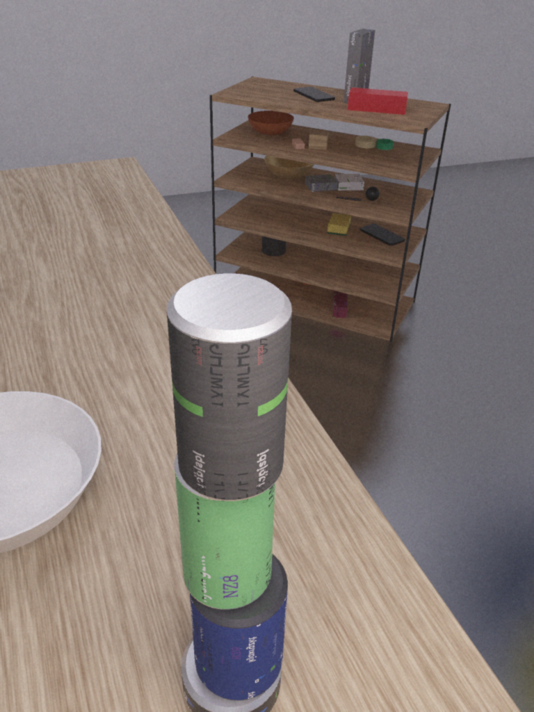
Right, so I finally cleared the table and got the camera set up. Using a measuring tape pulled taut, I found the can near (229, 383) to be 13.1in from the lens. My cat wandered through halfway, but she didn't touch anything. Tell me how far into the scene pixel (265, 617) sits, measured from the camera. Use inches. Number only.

18.3

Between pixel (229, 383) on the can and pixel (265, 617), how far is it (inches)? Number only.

8.6

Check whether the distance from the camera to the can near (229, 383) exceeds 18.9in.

no

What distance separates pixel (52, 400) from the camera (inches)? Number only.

31.9

